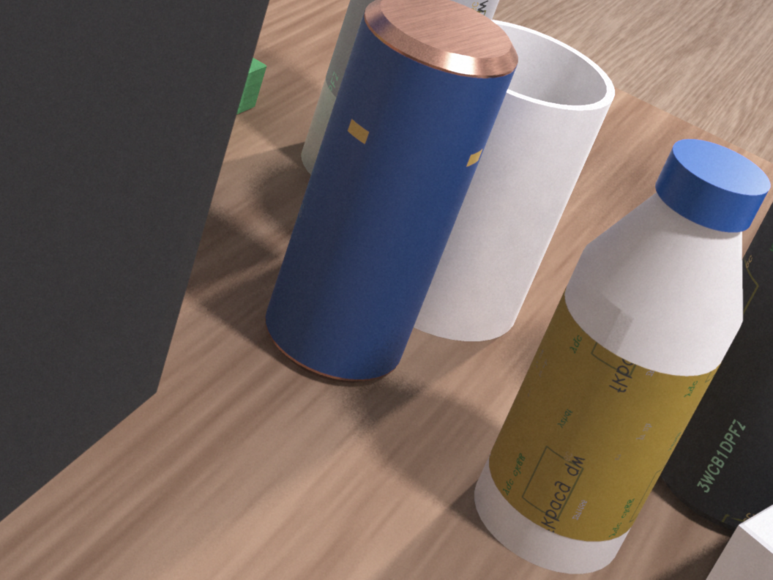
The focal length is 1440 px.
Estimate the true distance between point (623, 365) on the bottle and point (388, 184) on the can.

around 99mm

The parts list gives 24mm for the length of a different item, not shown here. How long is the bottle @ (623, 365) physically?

around 147mm

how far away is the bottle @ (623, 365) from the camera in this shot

around 428mm

